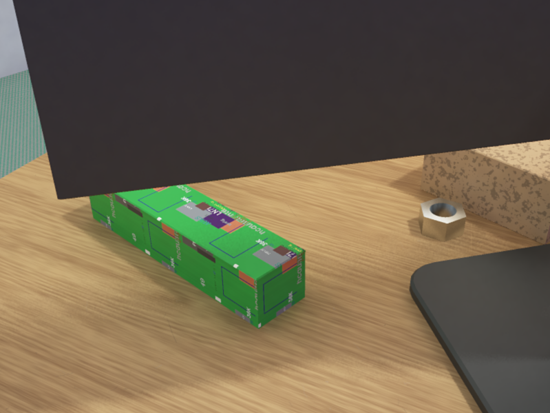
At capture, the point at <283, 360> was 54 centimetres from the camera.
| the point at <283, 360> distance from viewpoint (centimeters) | 54 |
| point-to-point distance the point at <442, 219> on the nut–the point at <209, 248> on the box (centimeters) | 23.6 |
